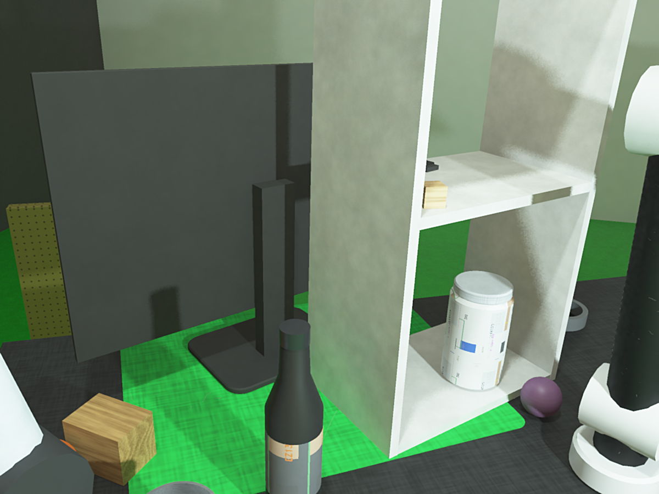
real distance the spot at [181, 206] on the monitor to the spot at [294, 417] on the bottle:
33.3 centimeters.
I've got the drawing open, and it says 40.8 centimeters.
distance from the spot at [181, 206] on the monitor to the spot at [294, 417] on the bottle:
40.8 centimeters.
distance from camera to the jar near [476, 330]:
96 centimeters.
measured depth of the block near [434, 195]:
76.6 centimeters.
